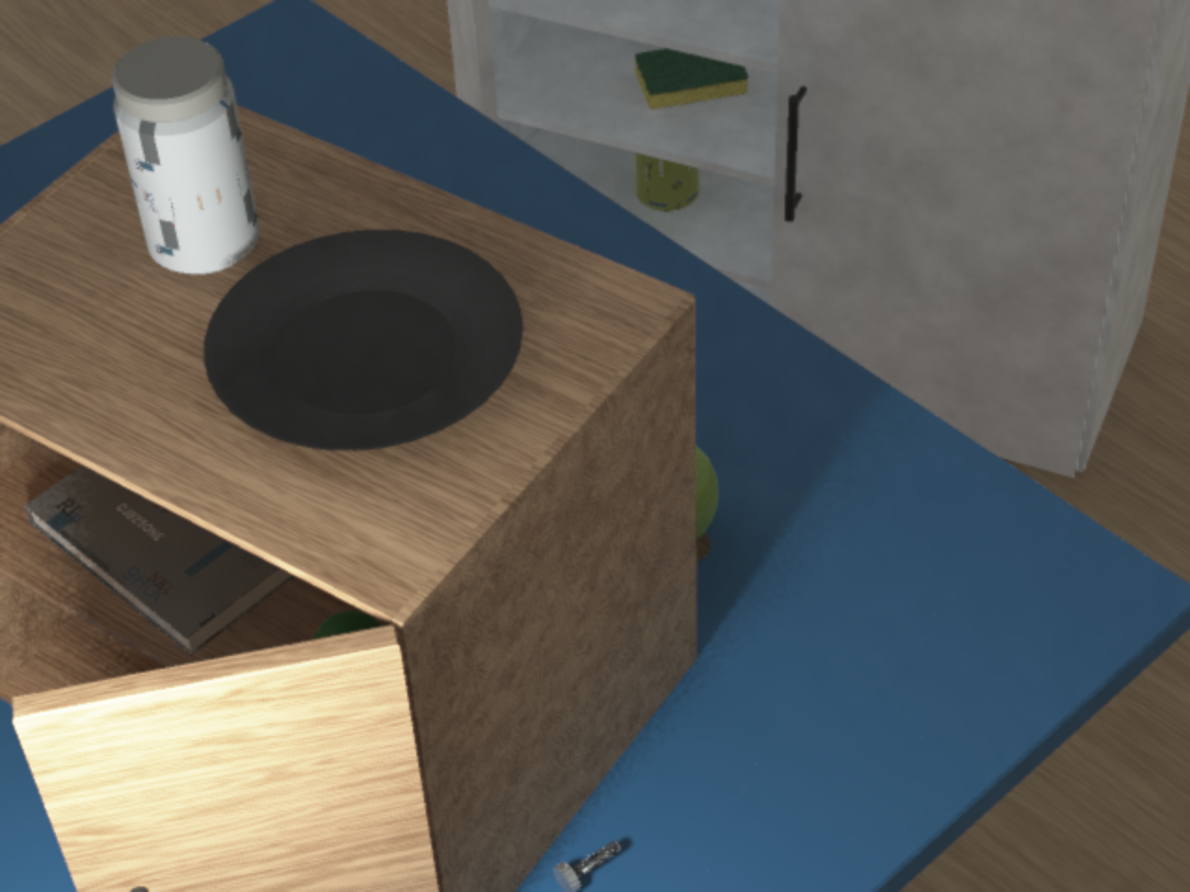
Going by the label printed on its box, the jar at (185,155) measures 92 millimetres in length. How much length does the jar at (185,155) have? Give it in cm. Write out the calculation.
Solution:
True size = 9.2 cm (as stated)
Answer: 9.2 cm
